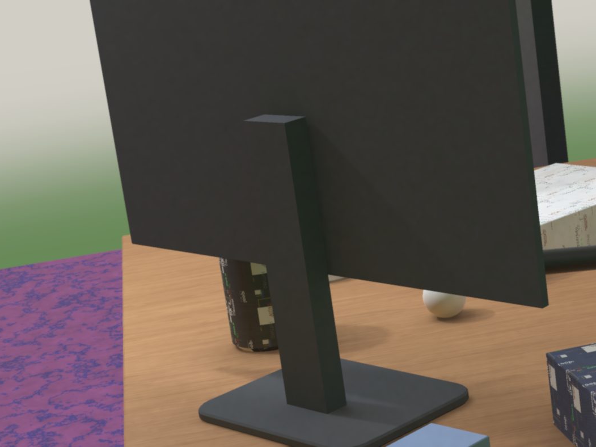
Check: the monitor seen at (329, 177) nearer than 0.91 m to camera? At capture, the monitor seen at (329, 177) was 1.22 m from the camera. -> No.
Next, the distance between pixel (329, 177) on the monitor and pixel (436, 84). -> 0.15 m.
